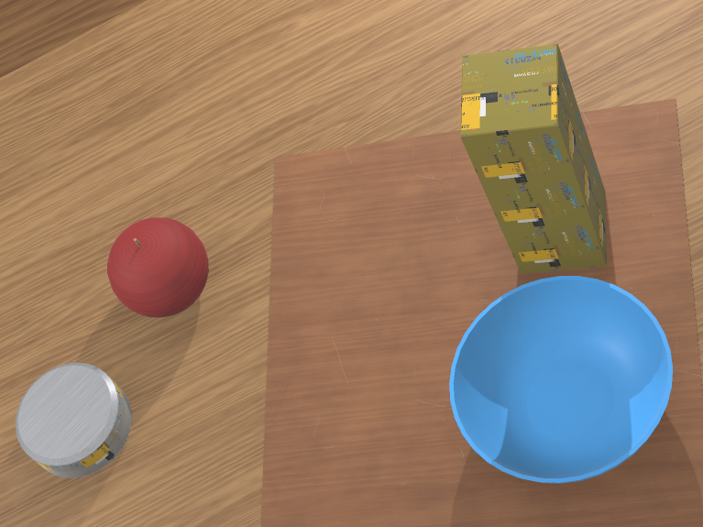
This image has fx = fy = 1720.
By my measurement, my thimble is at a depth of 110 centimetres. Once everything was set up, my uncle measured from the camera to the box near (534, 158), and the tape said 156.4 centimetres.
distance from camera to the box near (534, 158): 156.4 centimetres
